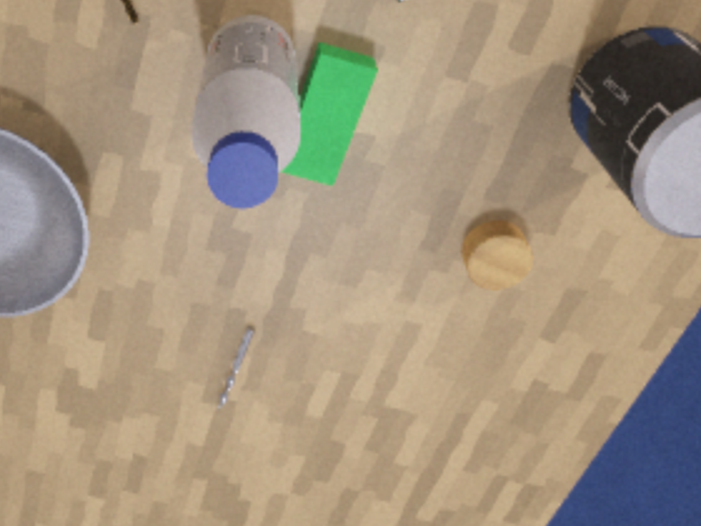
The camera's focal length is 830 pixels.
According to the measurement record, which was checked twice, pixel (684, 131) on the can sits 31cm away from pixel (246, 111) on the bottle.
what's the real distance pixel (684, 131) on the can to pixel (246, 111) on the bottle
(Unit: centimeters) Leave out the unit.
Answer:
31
